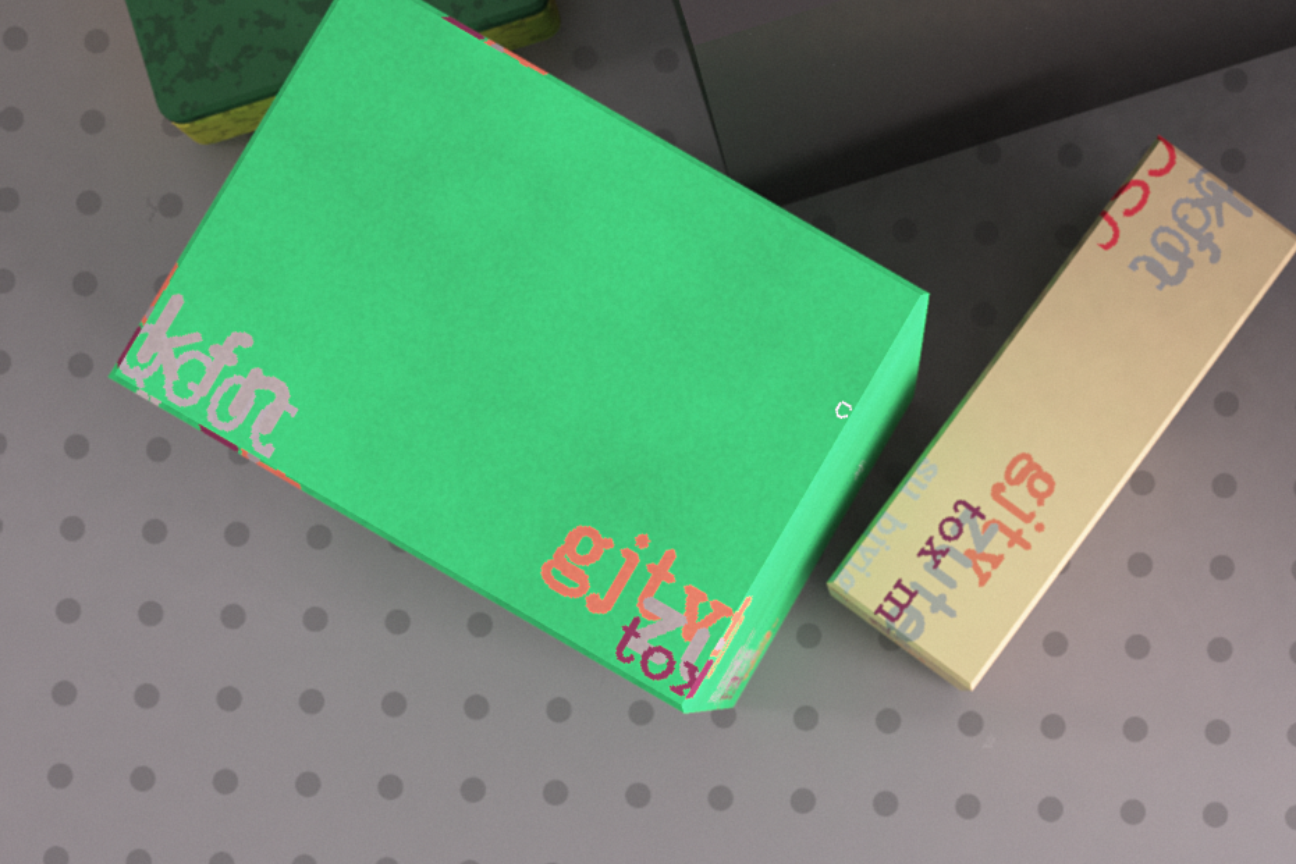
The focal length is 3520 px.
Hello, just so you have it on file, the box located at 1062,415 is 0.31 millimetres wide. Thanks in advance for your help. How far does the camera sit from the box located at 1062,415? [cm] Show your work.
0.31 millimetres can't be right, so I'll go by the picture.
True size ≈ 2.8 cm
Opposite edges: (992, 362), (1135, 468)
Size in pixels = √((1135 − 992)² + (468 − 362)²) = 178 px
Depth = focal length × true size ÷ size in pixels = 3520 × 2.8 ÷ 178 = 55.4 cm
